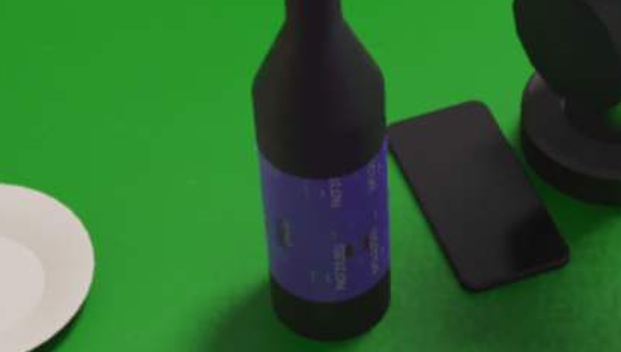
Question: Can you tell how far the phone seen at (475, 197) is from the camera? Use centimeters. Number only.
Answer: 133.6

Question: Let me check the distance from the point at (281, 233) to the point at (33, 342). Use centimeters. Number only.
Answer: 17.4

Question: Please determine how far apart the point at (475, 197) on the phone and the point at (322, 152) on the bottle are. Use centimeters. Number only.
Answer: 21.8

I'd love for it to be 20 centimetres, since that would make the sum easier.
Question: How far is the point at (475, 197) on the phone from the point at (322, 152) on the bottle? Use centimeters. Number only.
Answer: 21.8

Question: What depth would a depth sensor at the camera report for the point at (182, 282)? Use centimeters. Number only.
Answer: 131.1

